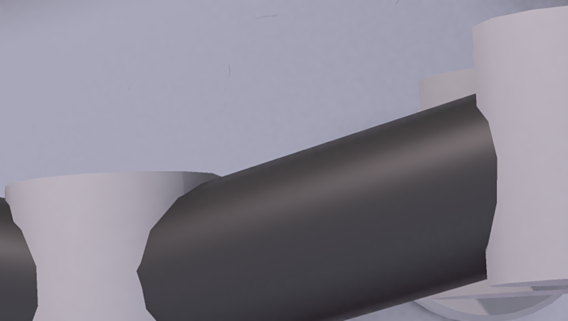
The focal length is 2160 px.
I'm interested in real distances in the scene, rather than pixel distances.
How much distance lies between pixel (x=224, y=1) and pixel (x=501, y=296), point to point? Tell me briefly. As the crow flies, pixel (x=224, y=1) to pixel (x=501, y=296) is 279 mm.
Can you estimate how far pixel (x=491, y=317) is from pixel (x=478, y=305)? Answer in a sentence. The segment joining pixel (x=478, y=305) and pixel (x=491, y=317) has a length of 11 mm.
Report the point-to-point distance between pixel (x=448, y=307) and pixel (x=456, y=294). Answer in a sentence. In the real scene, pixel (x=448, y=307) and pixel (x=456, y=294) are separated by 173 mm, point to point.
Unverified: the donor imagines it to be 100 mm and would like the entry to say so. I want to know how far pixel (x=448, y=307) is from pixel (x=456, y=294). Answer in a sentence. Measured in 3D, the distance from pixel (x=448, y=307) to pixel (x=456, y=294) is 173 mm.
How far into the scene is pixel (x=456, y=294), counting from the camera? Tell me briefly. The camera sees pixel (x=456, y=294) at a depth of 1111 mm.
